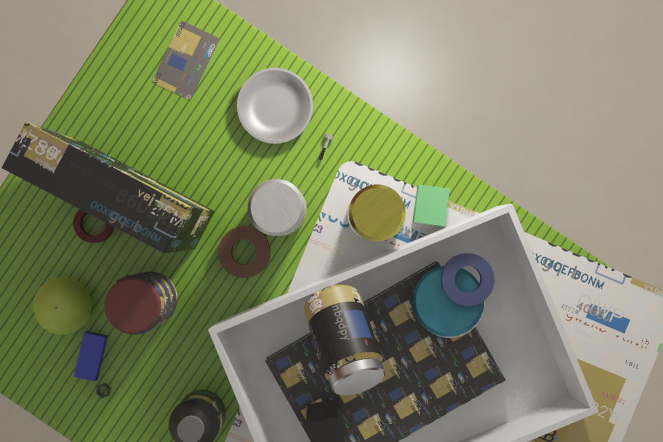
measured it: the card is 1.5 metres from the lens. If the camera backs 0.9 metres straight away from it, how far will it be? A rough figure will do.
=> Going by the figure you gave, it's 2.4 metres.
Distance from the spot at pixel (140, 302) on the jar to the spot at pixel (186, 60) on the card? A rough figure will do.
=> As the crow flies, the spot at pixel (186, 60) on the card to the spot at pixel (140, 302) on the jar is 0.3 metres.
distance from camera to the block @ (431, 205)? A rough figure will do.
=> The depth at the block @ (431, 205) is 1.5 metres.
